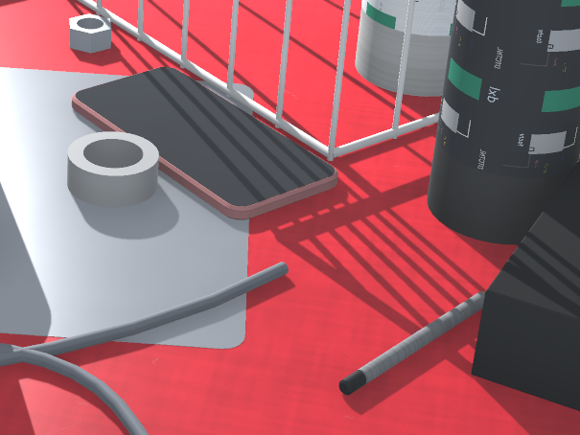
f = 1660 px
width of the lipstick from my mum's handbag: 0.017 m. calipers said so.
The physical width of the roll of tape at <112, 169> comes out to 0.047 m.
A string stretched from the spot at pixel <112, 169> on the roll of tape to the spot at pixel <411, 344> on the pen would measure 0.194 m.
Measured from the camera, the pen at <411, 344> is 0.767 m away.
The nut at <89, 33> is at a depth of 1.022 m.
